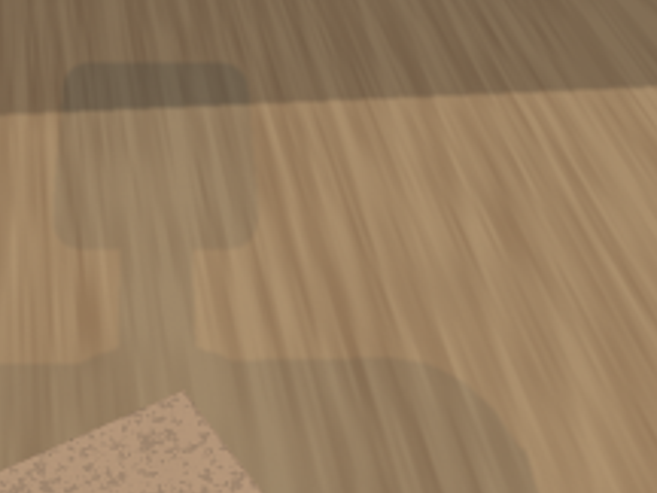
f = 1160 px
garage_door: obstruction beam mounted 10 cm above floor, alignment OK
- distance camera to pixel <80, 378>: 23.3 cm
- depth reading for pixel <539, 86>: 33.1 cm
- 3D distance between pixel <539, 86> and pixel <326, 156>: 7.1 cm
